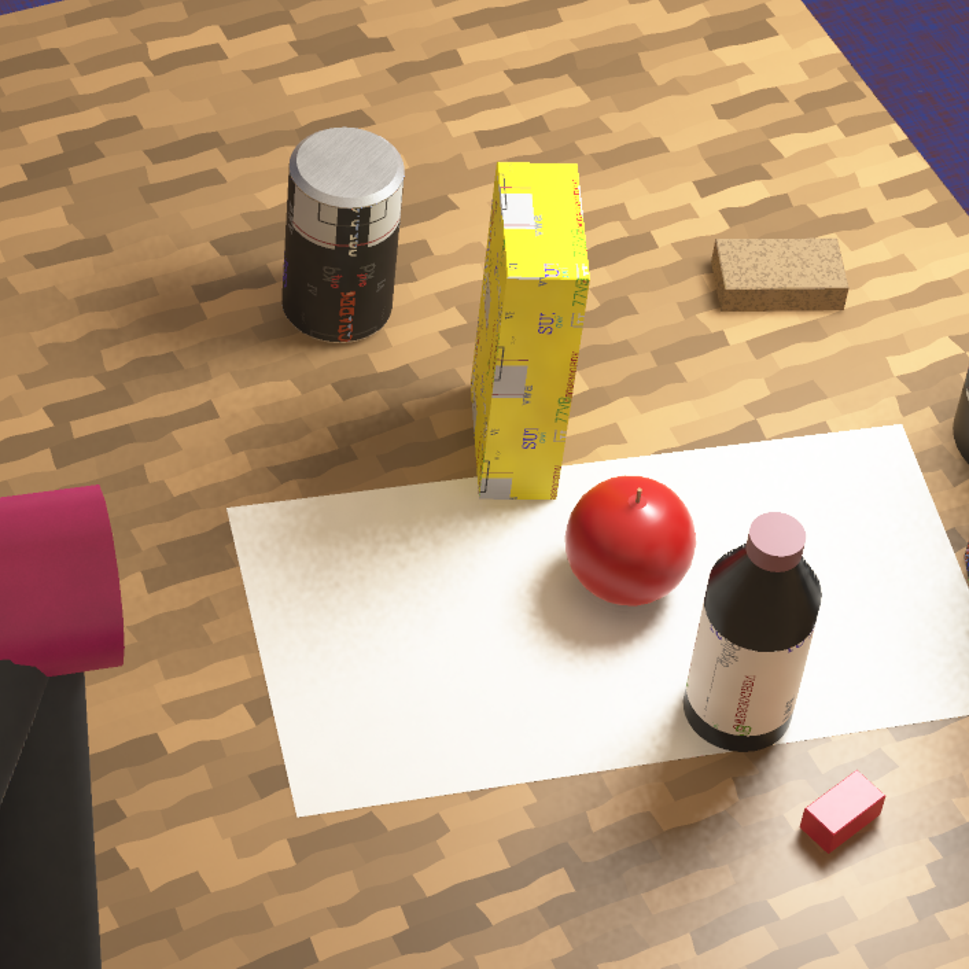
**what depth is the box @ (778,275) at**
2.02 m.

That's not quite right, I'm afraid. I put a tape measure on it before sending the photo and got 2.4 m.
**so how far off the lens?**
2.4 m.

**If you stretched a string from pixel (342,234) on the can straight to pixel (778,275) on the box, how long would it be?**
0.34 m.

